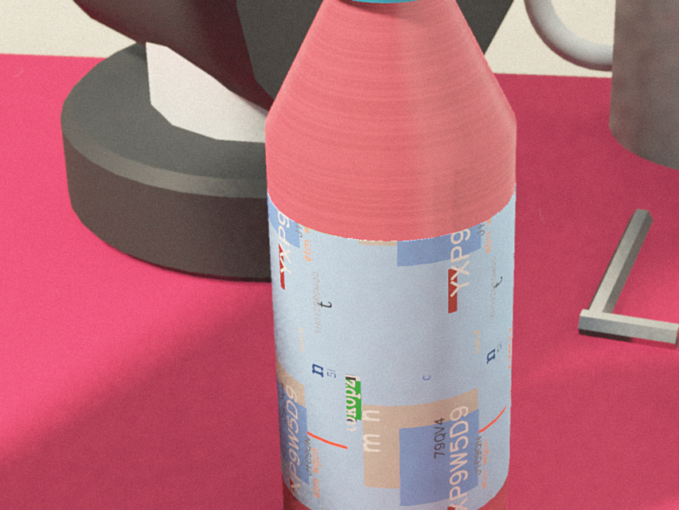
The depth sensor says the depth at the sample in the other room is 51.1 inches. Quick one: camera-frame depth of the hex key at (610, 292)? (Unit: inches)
20.9
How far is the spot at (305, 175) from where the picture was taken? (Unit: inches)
15.1
